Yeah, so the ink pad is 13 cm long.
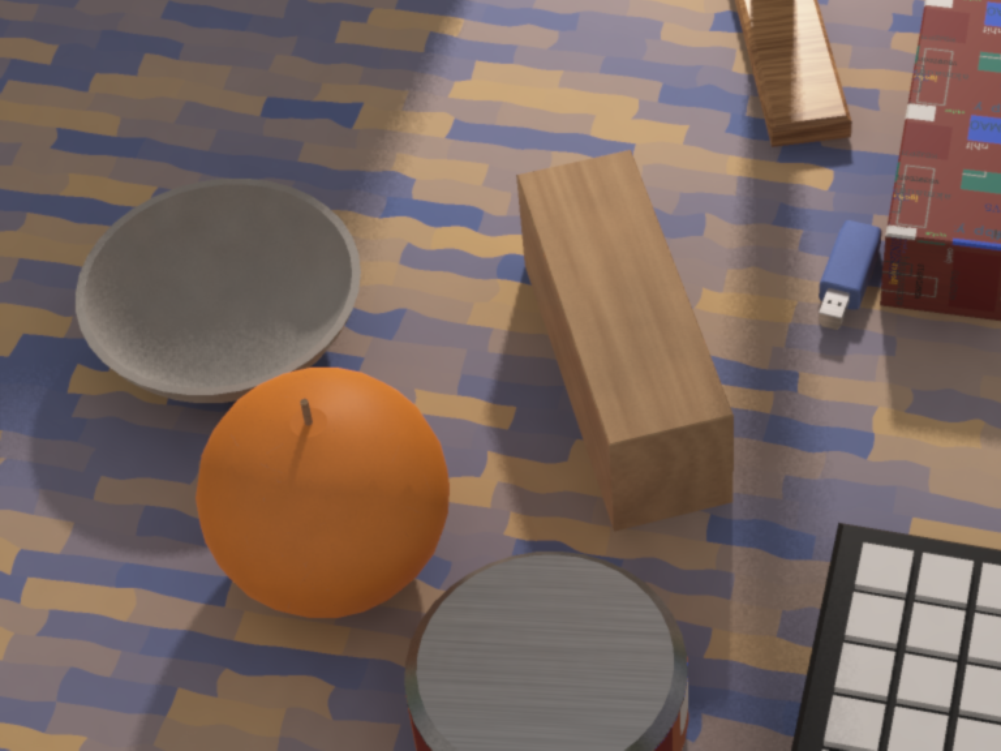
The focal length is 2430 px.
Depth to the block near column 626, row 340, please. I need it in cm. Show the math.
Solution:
True size ≈ 13.0 cm
Edges: (569, 163), (686, 512)
Apparent size = √((686 − 569)² + (512 − 163)²) = 368 px
Distance from the camera = focal length × true size / apparent size = 2430 × 13.0 / 368 = 85.8 cm
